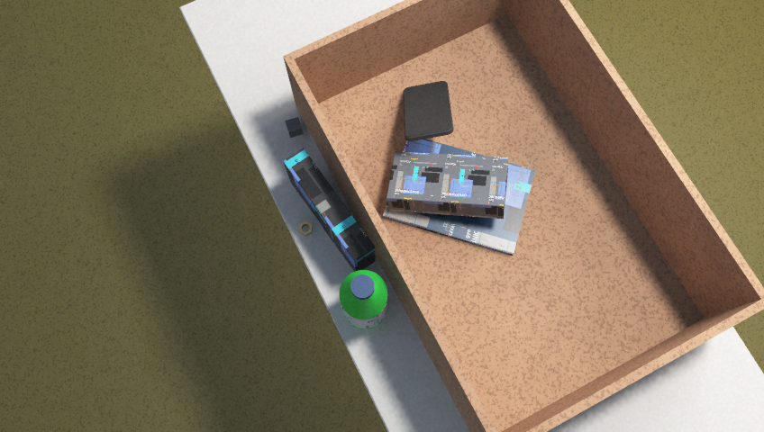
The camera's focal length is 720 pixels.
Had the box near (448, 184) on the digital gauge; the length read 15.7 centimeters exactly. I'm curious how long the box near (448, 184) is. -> 15.7 centimeters
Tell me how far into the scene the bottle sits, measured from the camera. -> Around 84.4 centimeters
